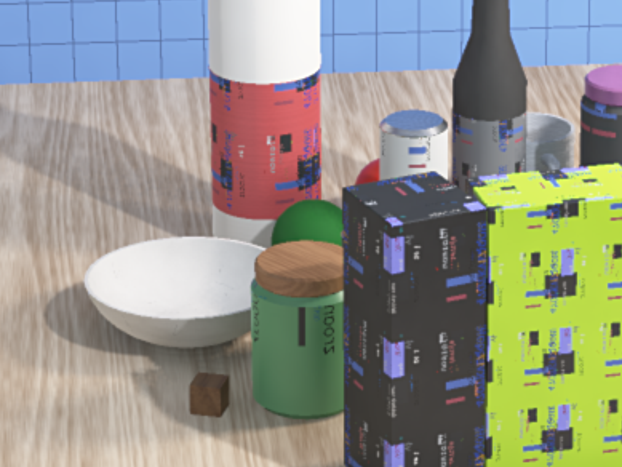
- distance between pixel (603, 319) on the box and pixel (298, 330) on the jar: 0.2 m
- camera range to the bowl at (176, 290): 2.5 m
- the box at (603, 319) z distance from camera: 2.2 m
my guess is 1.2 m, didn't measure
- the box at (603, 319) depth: 2.2 m
